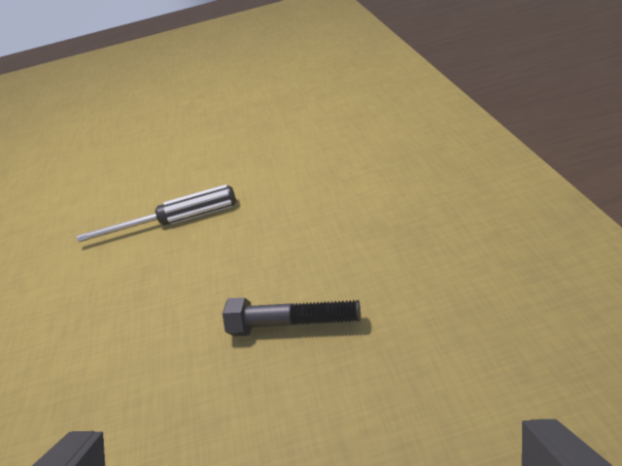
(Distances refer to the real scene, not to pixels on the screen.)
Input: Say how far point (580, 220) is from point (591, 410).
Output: 17 centimetres.
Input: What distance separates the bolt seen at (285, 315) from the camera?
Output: 37.3 centimetres.
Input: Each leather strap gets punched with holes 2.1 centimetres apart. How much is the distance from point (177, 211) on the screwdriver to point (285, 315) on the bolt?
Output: 19 centimetres.
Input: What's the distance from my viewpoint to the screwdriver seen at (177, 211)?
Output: 50.8 centimetres.
